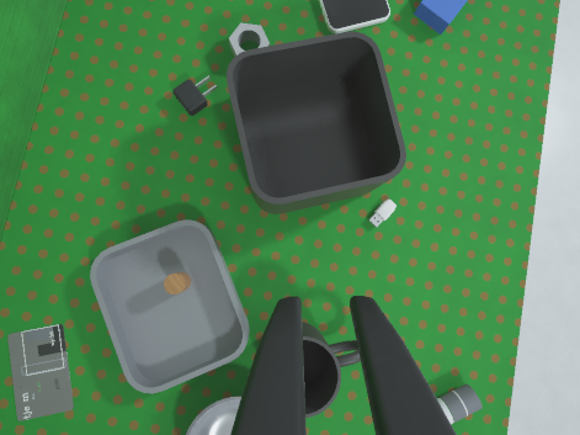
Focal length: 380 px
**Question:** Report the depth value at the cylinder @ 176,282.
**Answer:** Somewhere near 37.5 cm.

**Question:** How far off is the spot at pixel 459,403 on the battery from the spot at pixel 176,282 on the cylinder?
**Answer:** My estimate is 31.1 cm.

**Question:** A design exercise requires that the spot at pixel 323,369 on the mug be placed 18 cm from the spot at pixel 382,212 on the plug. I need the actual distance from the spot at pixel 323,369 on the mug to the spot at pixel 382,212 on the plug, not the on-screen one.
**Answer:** Estimated: 17.7 cm.

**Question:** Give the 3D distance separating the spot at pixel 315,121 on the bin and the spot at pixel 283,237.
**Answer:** ~13.5 cm

